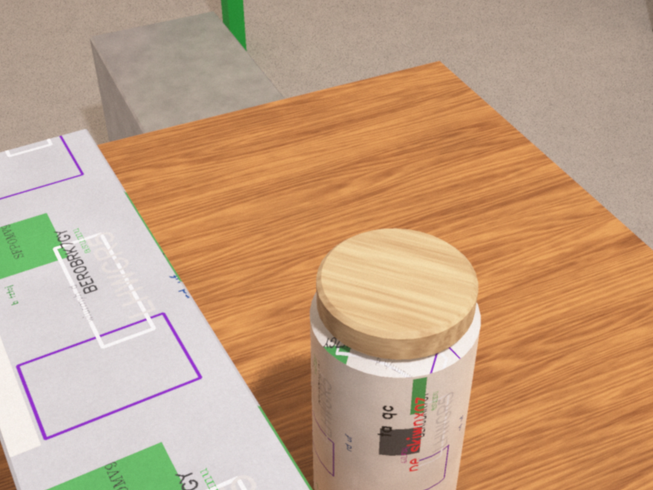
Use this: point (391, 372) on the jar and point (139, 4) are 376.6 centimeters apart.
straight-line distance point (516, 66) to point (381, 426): 323.2 centimeters
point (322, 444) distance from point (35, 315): 27.3 centimeters
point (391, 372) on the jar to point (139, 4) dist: 376.6 centimeters
